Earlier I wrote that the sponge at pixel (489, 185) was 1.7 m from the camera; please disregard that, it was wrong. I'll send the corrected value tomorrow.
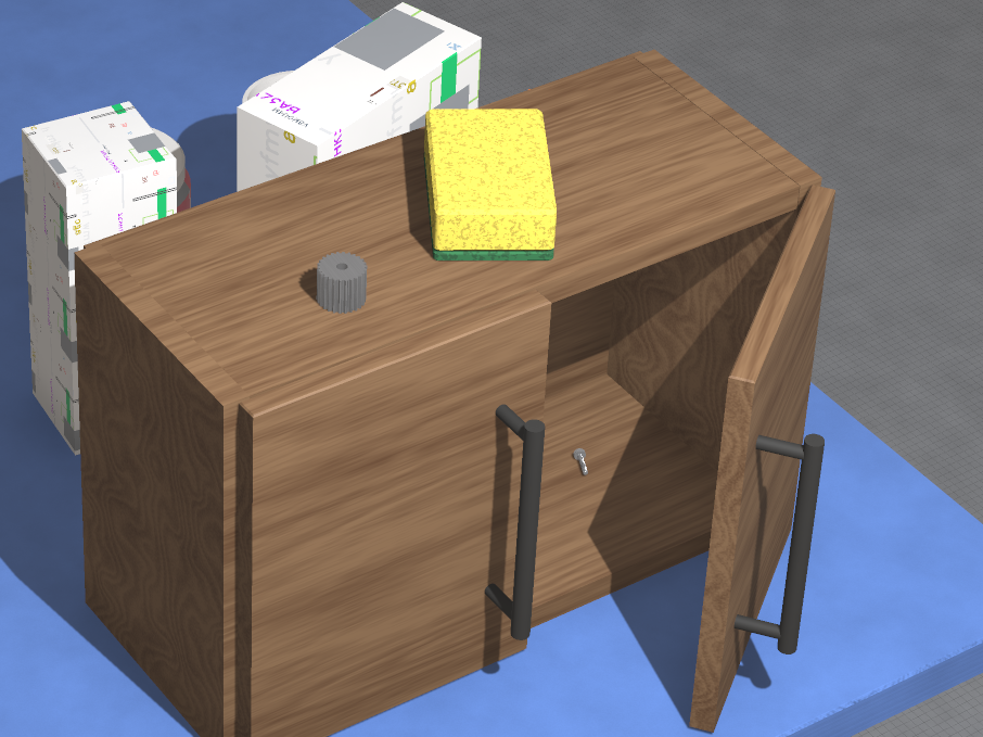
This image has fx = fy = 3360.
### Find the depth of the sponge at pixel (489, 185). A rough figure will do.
1.8 m

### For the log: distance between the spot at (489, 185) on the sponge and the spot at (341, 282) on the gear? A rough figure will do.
0.1 m

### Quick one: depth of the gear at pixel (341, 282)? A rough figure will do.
1.8 m

